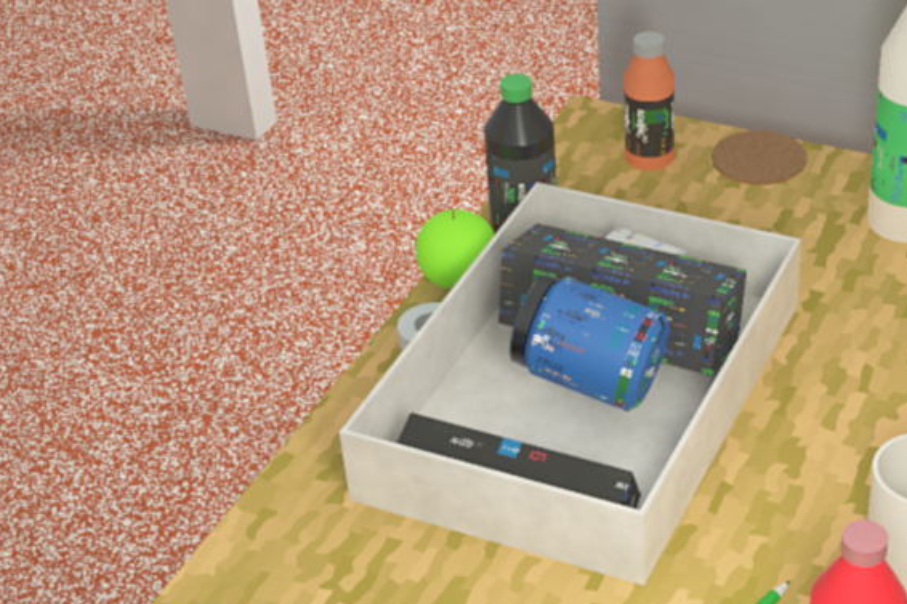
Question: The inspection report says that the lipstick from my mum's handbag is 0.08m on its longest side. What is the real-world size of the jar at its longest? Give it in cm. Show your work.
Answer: Depth ~ 147.6 cm
Opposite edges: (517, 314), (657, 367)
Apparent size = sqrt((657 - 517)**2 + (367 - 314)**2) = 150 px
Focal length ~ 1800 px
Real size = depth * apparent size / focal length = 147.6 * 150 / 1800 = 12.3 cm
